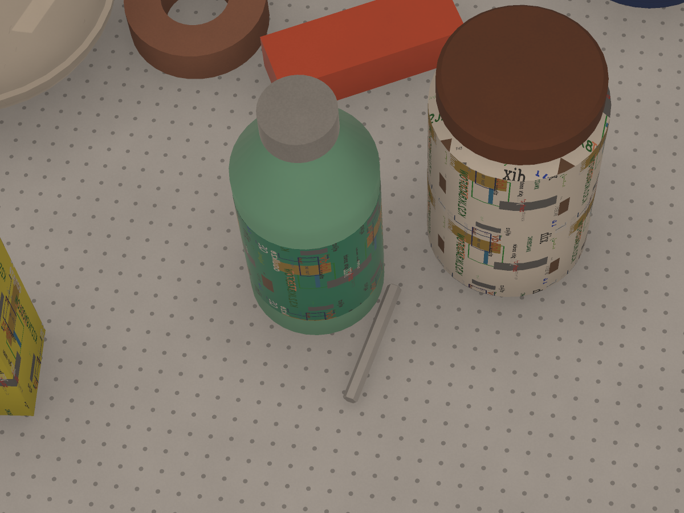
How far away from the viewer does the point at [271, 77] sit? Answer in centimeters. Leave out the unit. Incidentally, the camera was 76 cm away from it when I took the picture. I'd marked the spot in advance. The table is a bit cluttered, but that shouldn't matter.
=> 76
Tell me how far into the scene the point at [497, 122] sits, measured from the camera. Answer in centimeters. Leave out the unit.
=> 60.6
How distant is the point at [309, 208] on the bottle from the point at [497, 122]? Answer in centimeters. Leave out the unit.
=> 7.7
